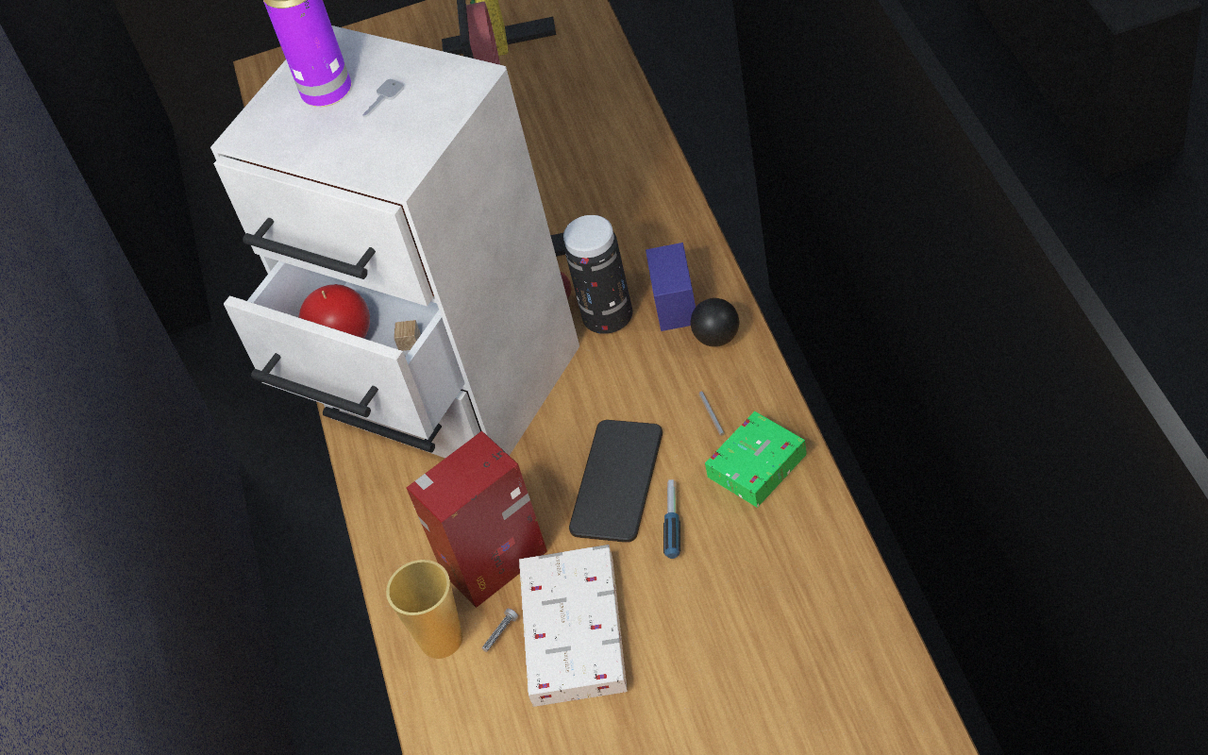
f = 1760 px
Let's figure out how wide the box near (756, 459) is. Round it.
0.1 meters wide.
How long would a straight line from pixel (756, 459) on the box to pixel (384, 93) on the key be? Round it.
It comes to 0.6 meters.
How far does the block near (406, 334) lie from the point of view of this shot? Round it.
The depth is 1.9 meters.
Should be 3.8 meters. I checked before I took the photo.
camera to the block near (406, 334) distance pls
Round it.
The answer is 3.8 meters.
